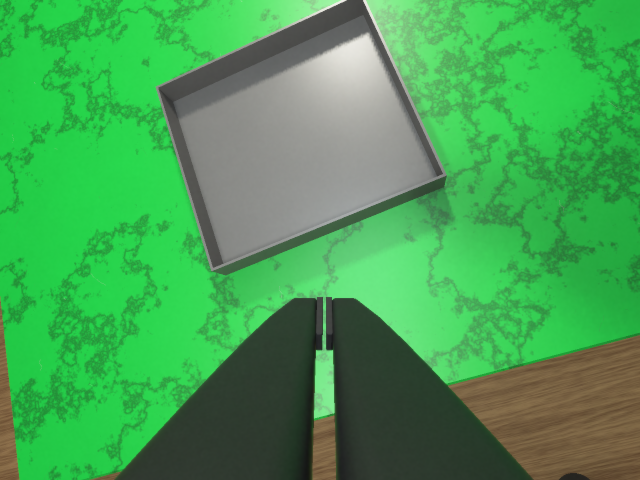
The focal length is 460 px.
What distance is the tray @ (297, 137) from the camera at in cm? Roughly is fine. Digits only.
43
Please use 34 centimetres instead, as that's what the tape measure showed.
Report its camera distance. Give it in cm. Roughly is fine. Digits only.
34
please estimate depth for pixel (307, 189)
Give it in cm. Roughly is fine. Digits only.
33
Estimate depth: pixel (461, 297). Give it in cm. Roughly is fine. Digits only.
30
